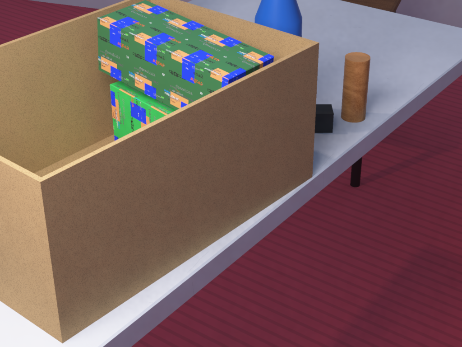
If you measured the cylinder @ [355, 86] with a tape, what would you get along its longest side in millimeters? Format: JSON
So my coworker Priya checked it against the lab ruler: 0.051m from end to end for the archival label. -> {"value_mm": 92}
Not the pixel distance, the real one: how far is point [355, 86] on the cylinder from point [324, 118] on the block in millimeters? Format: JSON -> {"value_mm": 59}
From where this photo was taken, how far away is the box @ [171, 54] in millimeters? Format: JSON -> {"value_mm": 925}
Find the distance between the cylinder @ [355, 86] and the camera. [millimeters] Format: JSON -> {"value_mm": 1118}
